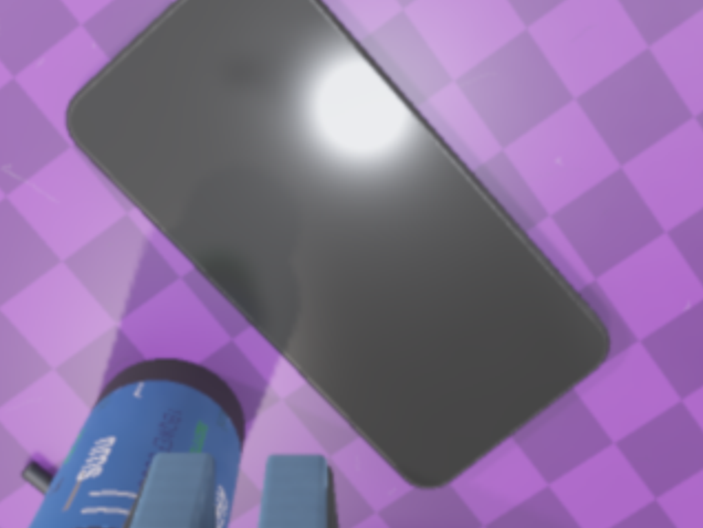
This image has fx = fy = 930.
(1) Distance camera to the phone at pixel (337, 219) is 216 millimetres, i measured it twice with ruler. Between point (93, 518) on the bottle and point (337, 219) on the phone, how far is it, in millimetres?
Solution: The 3D distance between point (337, 219) on the phone and point (93, 518) on the bottle comes to 83 millimetres.
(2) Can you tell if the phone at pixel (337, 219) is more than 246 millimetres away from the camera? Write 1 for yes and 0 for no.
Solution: 0
